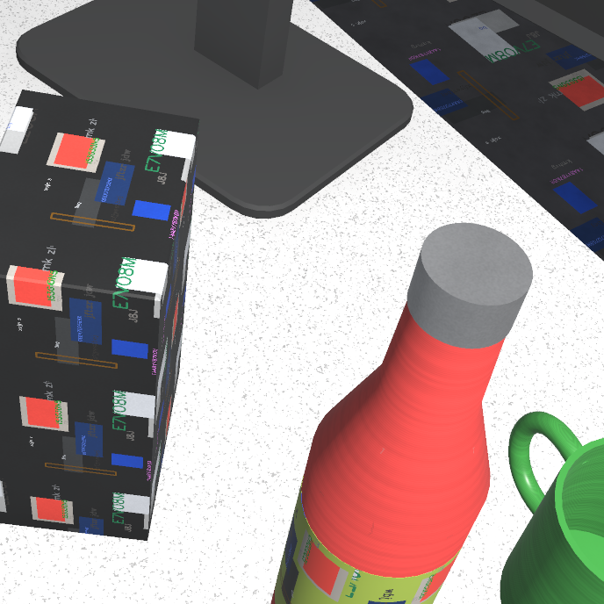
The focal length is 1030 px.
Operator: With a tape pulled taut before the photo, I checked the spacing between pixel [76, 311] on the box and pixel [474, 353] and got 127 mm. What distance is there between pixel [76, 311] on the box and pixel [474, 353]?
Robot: 127 mm
